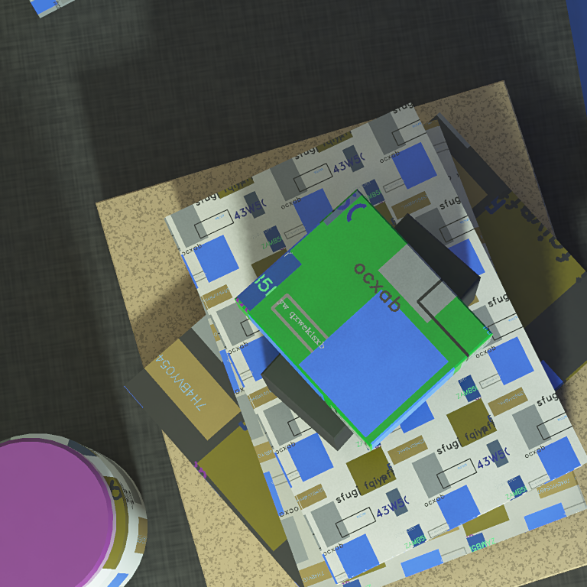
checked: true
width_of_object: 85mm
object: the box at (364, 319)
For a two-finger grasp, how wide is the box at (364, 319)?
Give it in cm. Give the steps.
Real size: about 8.5 cm (given)
So the width is 8.5 cm.
